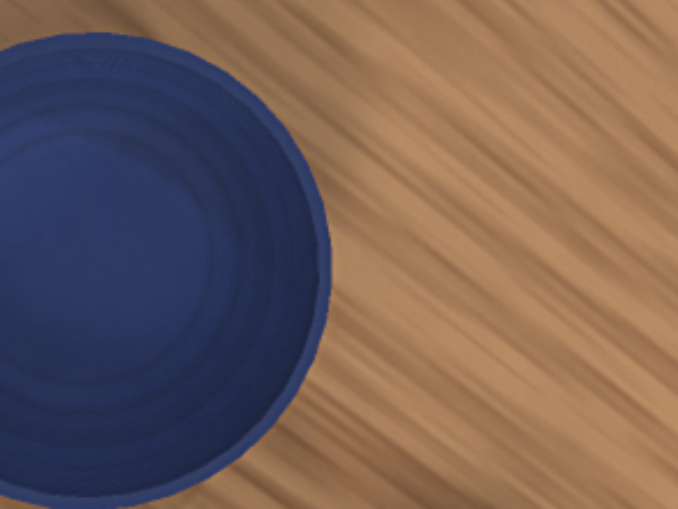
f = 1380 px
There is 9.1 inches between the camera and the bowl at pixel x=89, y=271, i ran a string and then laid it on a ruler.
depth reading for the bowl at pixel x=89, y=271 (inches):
9.1
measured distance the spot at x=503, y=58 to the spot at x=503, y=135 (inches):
0.5
